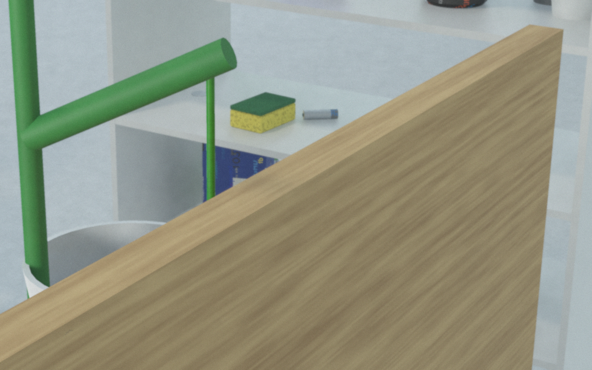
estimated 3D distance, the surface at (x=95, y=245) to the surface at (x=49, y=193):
2678 mm
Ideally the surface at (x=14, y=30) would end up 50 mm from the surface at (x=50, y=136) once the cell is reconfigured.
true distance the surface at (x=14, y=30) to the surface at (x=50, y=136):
47 mm
